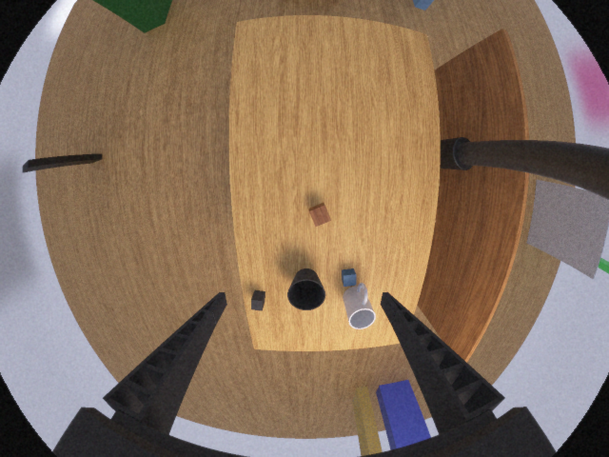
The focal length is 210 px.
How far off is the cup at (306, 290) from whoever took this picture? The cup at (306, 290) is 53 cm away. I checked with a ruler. 53 cm
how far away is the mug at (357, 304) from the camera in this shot 47 cm
